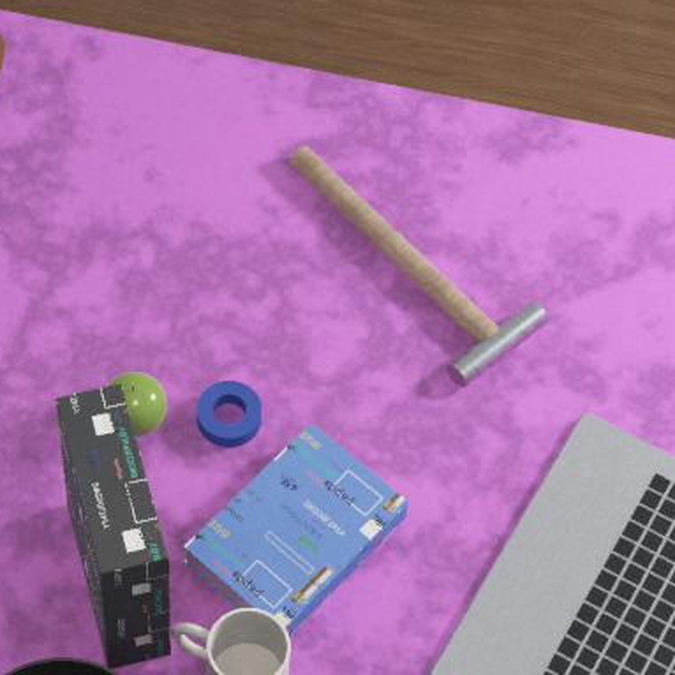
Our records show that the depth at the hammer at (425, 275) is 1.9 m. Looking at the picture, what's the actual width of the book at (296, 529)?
0.11 m
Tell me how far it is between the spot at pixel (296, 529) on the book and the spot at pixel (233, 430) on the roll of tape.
0.11 m
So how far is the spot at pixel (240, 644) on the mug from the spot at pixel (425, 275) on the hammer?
0.37 m
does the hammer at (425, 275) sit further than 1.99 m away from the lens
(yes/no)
No
